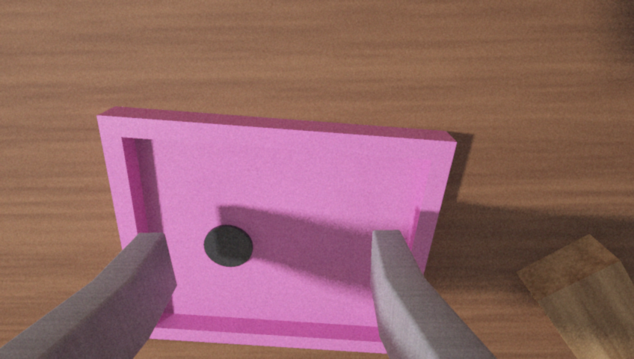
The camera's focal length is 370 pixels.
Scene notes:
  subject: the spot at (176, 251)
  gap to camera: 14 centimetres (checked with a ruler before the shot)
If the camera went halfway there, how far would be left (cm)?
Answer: That would be 7 centimetres.
